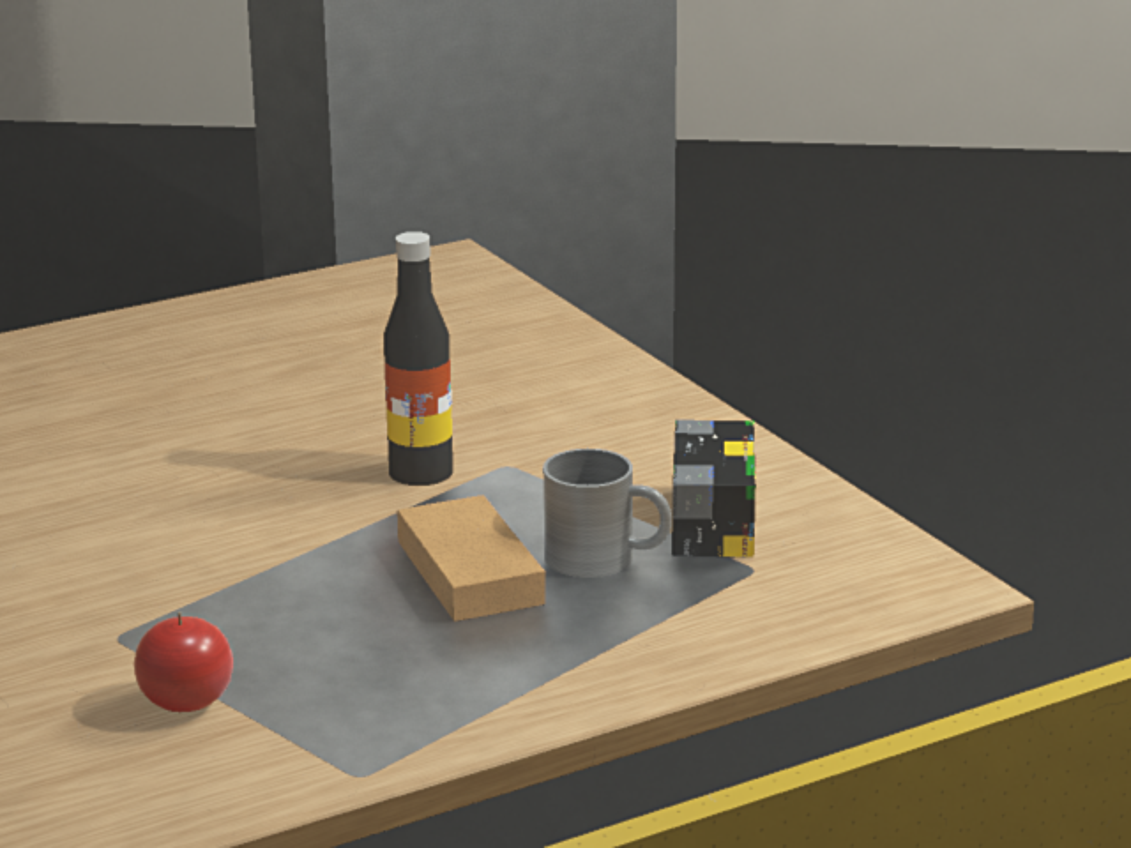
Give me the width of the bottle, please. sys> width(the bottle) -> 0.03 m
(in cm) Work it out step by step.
True span ≈ 3.0 cm, as given
Answer: 3.0 cm
